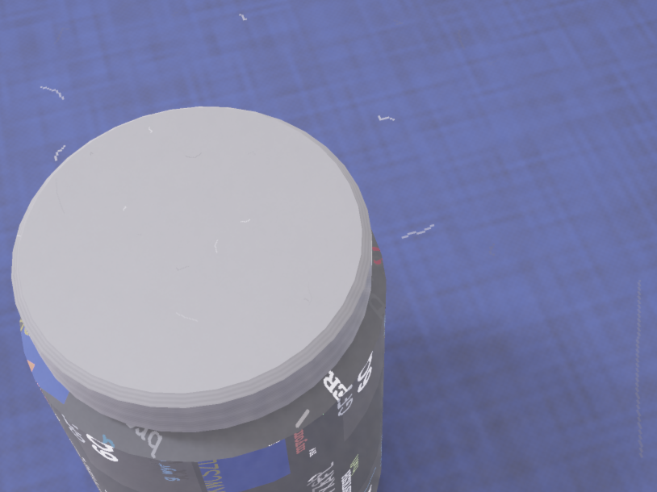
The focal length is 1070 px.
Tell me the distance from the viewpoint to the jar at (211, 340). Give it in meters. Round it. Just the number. 0.2
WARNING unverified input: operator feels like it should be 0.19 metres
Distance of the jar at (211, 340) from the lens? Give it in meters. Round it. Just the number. 0.2
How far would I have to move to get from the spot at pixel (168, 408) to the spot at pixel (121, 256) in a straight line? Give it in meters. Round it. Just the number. 0.03
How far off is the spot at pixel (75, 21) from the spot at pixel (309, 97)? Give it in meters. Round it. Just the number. 0.1
